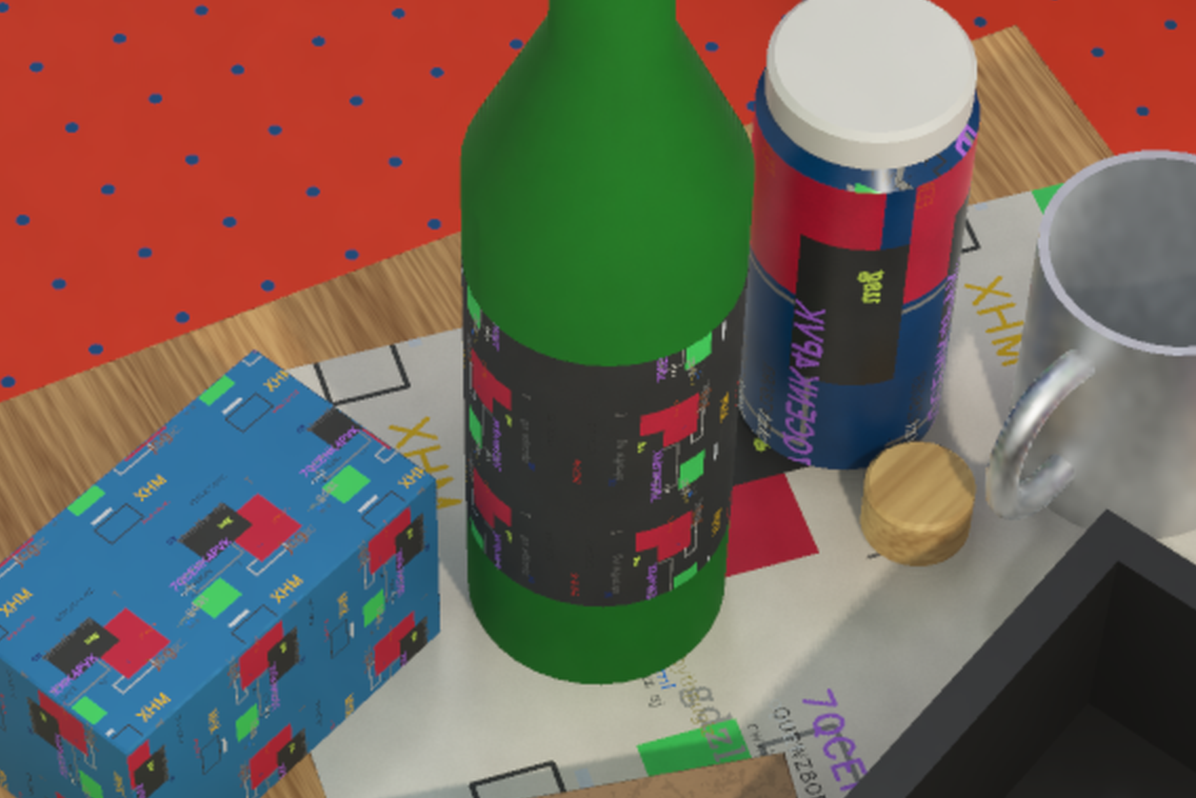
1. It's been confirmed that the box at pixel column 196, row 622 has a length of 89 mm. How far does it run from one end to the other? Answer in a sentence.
Along its longest axis, the box at pixel column 196, row 622 measures 89 mm.
